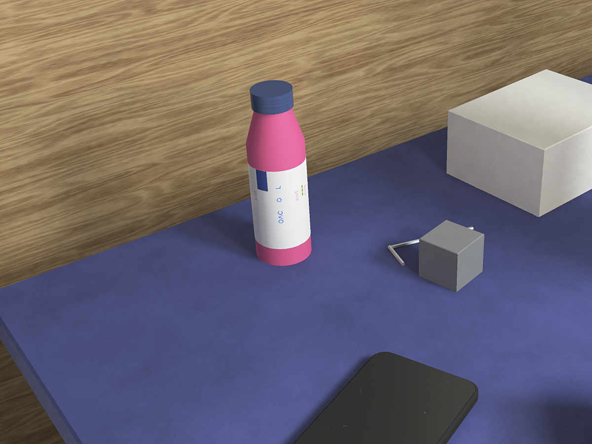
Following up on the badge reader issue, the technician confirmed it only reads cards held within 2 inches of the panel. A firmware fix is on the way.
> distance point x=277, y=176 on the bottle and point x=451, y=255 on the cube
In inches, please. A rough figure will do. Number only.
5
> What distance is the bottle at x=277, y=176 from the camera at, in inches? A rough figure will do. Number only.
27
